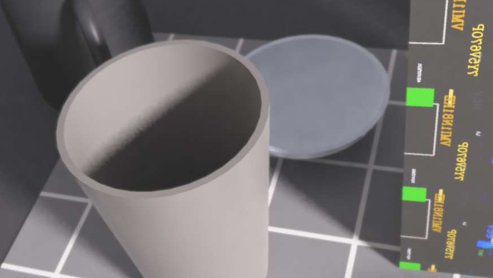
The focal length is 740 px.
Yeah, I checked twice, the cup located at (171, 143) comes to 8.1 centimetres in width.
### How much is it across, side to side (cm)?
8.1 cm

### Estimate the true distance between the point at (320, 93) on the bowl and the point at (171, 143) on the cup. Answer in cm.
I get 12.4 cm.

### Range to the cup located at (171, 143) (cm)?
That's 36.3 cm.

